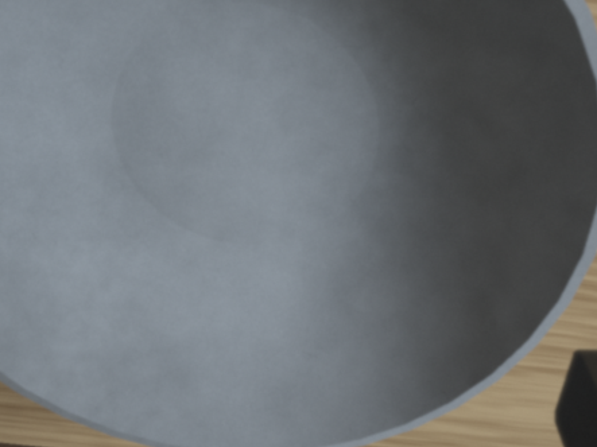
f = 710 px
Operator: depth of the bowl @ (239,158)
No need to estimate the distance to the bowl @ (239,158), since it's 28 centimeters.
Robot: 28 centimeters
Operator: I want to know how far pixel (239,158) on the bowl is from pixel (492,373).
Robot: 12.7 centimeters
